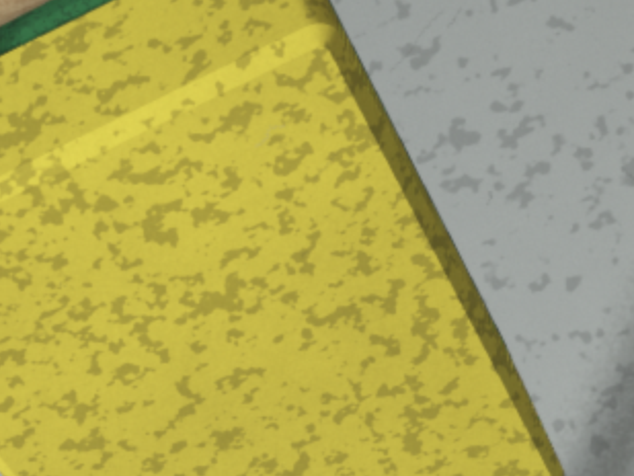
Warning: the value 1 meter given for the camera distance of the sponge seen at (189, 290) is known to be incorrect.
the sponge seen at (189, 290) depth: 0.375 meters
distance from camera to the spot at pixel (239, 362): 0.387 meters
